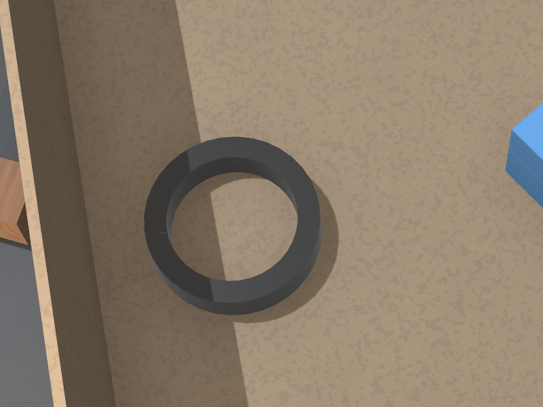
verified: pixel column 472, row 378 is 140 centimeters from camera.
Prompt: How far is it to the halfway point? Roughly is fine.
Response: 70 centimeters

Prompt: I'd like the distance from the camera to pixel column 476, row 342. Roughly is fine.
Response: 141 centimeters

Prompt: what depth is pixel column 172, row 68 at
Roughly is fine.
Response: 151 centimeters

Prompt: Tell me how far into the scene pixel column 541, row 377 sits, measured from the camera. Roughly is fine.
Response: 140 centimeters

